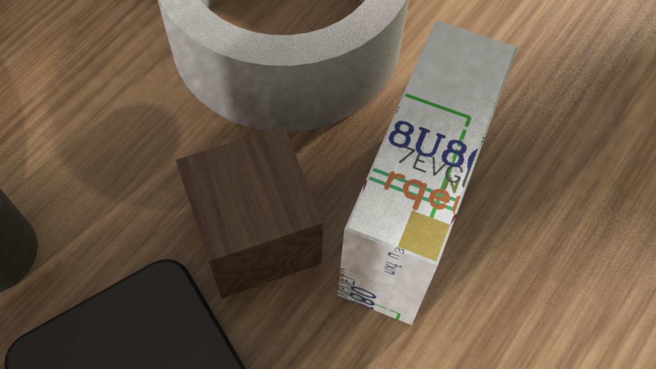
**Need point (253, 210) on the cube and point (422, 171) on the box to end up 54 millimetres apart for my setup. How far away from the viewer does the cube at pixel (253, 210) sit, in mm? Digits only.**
260

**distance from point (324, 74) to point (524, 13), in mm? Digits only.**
117

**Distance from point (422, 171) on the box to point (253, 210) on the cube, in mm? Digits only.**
60

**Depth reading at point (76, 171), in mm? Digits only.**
310

